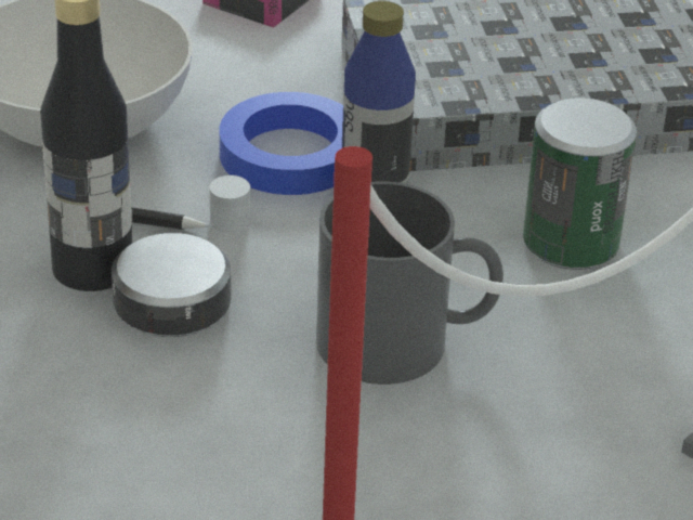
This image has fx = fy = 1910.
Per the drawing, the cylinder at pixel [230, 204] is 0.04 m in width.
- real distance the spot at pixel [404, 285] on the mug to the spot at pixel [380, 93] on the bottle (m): 0.26
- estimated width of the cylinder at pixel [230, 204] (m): 0.04
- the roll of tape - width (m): 0.13
